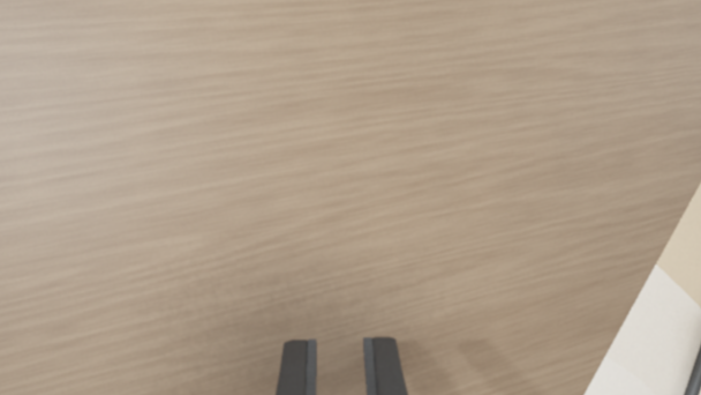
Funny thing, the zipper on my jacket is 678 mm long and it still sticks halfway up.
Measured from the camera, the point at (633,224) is 269 mm away.
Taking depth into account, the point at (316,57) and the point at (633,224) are 154 mm apart.
